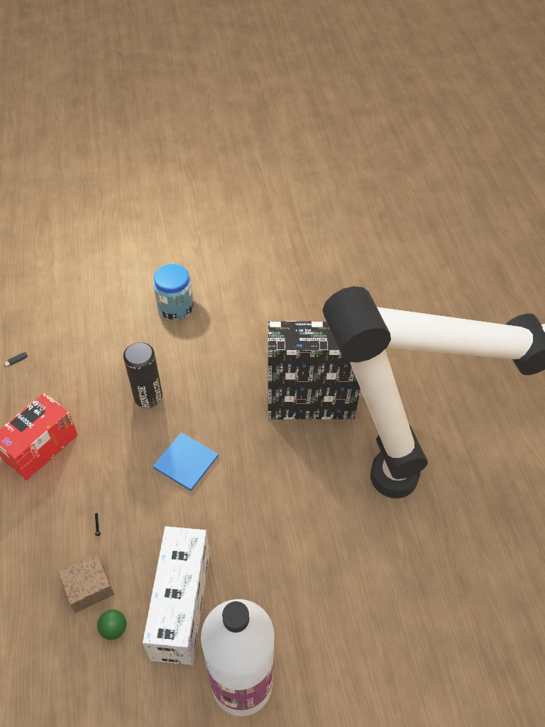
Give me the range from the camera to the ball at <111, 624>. The ball at <111, 624> sits 1085 mm from the camera.
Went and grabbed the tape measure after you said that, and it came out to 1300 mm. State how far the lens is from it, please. The ball at <111, 624> has a depth from the camera of 1300 mm.
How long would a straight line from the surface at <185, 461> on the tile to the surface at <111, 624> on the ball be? A string stretched from the surface at <185, 461> on the tile to the surface at <111, 624> on the ball would measure 362 mm.
